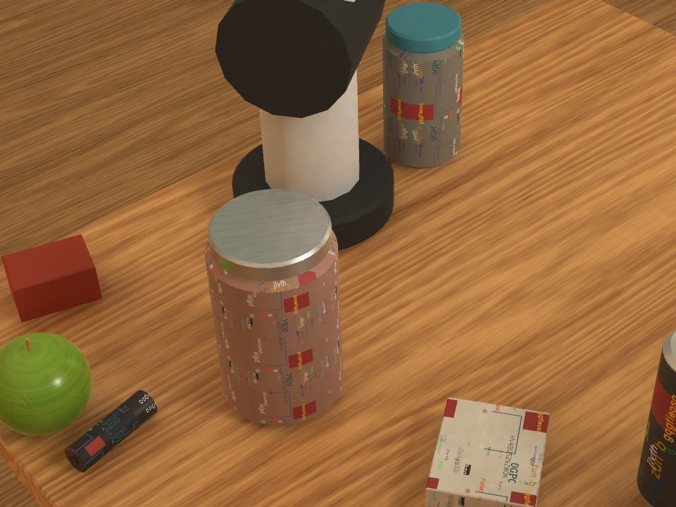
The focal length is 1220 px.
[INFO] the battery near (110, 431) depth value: 85.6 cm
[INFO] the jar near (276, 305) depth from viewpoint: 79.7 cm
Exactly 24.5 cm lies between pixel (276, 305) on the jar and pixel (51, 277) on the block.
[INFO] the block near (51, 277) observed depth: 95.7 cm
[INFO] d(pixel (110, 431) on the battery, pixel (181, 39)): 201.1 cm
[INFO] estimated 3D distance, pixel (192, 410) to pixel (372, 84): 177.3 cm
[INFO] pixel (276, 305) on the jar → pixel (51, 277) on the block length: 24.5 cm
